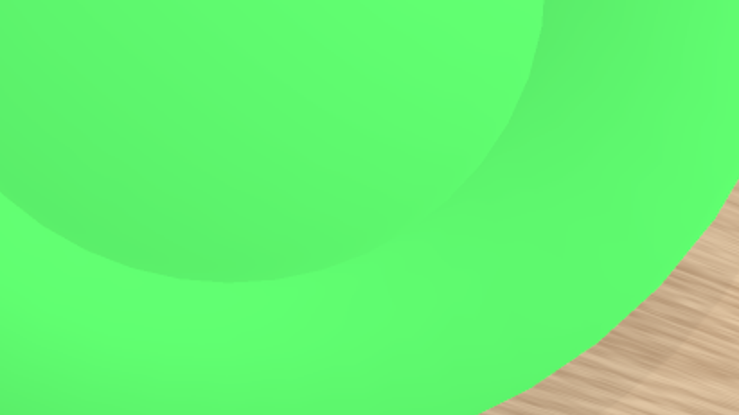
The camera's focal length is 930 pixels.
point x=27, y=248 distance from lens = 20.7 cm.
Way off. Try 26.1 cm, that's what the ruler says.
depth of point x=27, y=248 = 26.1 cm.
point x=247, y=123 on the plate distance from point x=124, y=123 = 3.3 cm.
